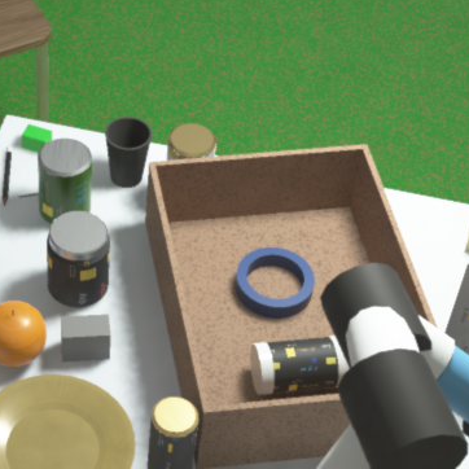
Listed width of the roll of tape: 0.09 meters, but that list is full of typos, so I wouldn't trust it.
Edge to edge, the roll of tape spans 0.1 meters.
